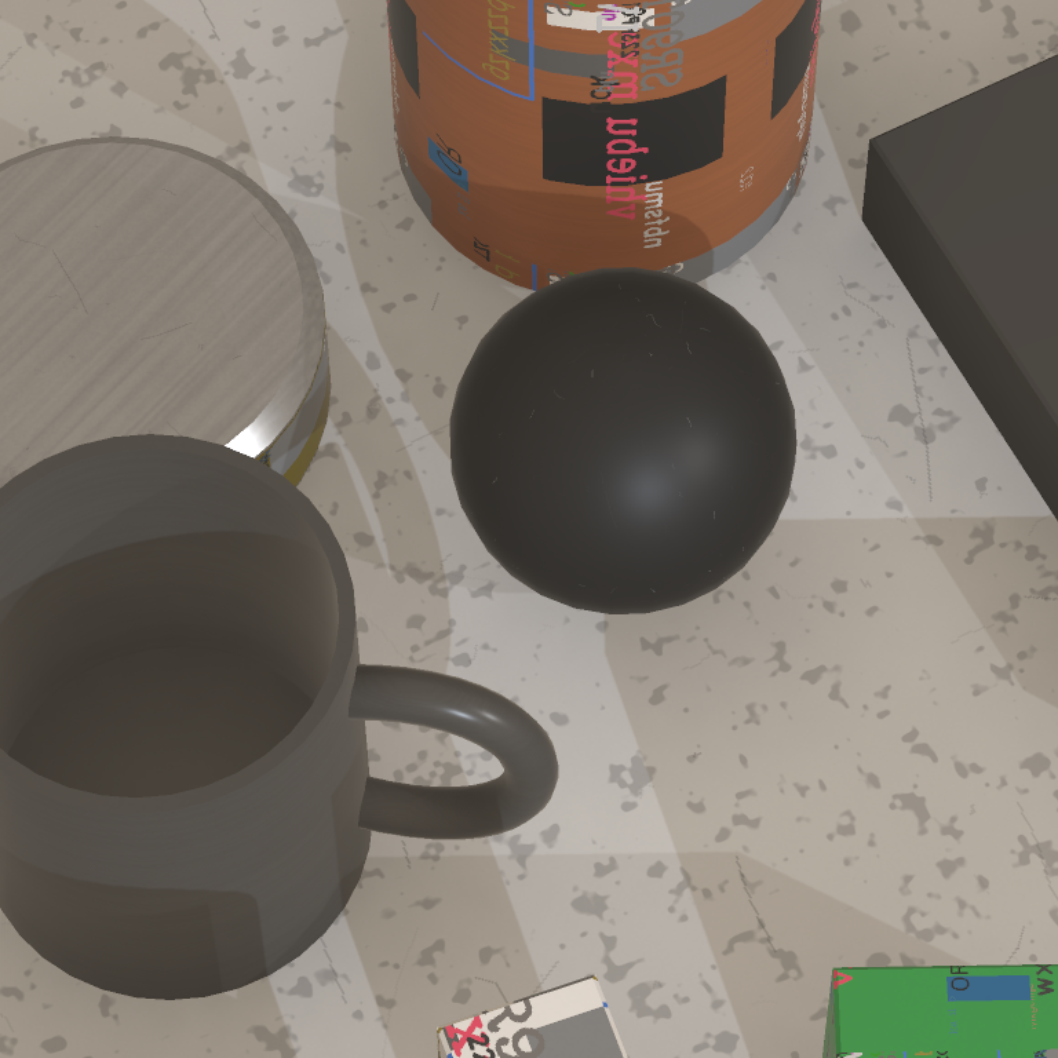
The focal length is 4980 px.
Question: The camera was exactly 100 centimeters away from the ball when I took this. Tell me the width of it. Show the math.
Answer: Distance = 100.0 cm (your figure)
Endpoints: (451, 440), (795, 440)
Size in the image = 795 − 451 = 344 px
Physical size = distance × size in the image ÷ focal length = 100.0 × 344 ÷ 4980 = 6.9 cm
